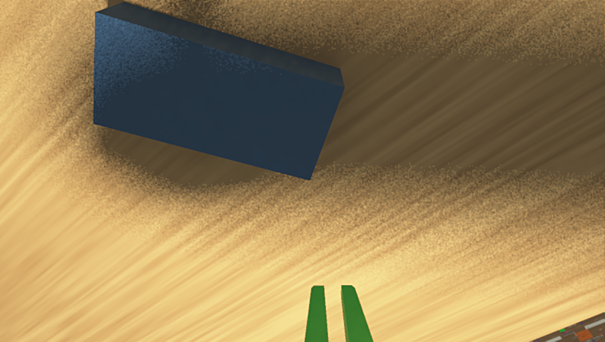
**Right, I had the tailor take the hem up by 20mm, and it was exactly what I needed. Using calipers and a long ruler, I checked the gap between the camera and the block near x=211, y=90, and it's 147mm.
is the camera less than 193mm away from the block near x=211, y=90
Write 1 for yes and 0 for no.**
1

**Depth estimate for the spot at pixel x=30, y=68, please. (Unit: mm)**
169

